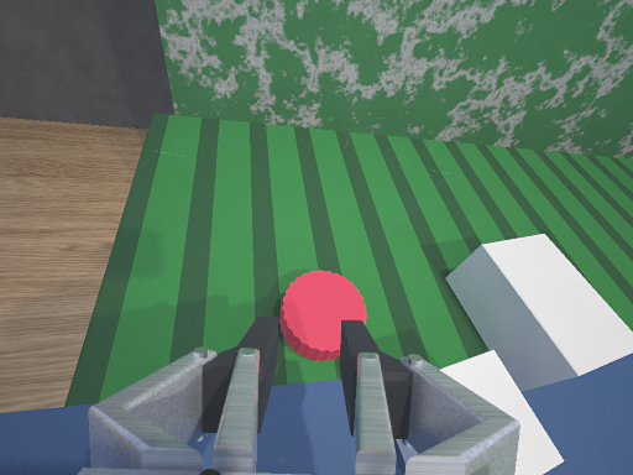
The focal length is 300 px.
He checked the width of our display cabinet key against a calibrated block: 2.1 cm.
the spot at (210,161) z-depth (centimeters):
29.2
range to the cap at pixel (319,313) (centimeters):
19.6
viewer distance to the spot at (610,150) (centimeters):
69.5
